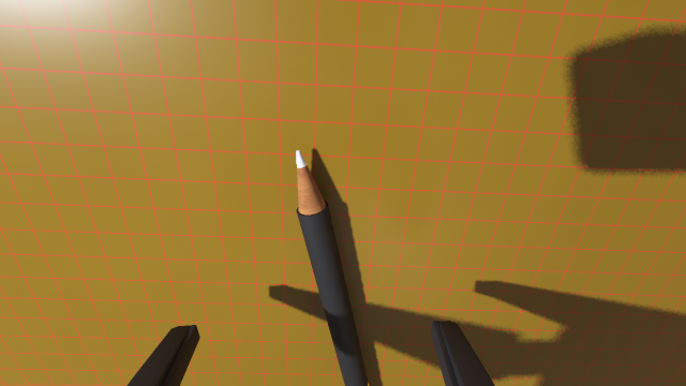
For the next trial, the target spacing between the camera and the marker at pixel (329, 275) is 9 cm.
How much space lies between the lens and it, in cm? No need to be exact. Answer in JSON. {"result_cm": 12}
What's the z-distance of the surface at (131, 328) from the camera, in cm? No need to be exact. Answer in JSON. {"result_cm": 15}
